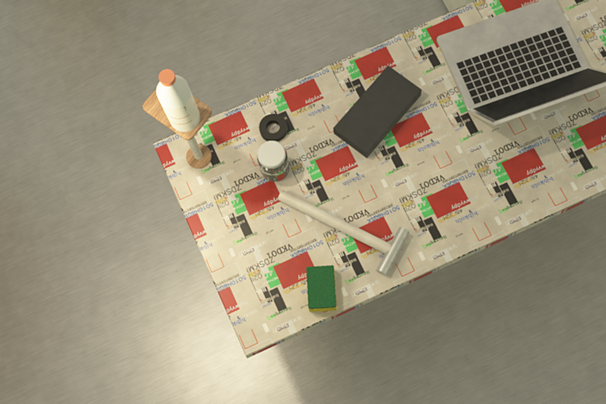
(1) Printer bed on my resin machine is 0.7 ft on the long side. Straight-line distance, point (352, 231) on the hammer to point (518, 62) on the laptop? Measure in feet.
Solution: 1.8 ft
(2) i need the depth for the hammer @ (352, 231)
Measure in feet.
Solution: 7.3 ft
